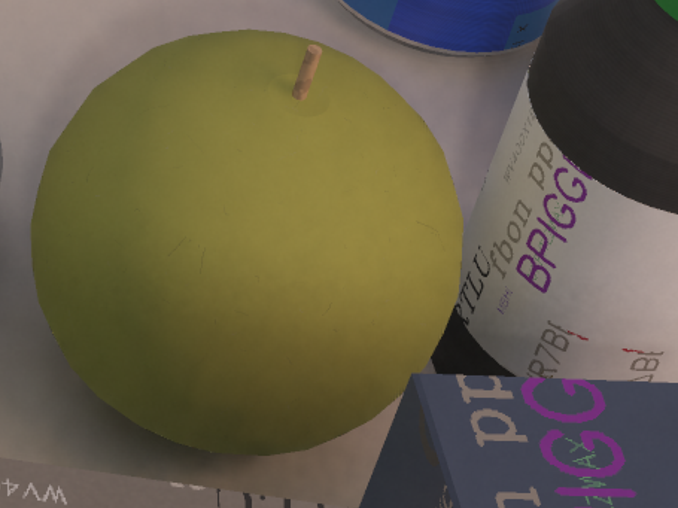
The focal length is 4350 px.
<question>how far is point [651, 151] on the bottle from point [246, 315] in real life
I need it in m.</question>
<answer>0.075 metres</answer>
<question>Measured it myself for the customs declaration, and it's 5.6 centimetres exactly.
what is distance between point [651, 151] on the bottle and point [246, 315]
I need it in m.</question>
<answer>0.056 metres</answer>
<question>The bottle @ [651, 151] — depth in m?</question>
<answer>0.543 metres</answer>
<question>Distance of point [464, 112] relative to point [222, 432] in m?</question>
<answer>0.101 metres</answer>
